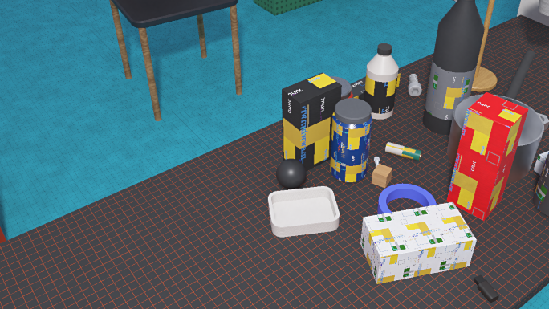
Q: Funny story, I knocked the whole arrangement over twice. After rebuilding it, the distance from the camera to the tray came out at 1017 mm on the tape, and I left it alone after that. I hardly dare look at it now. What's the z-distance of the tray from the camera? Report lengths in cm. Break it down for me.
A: Depth = 101.7 cm (from the question)
So the depth is 101.7 cm.
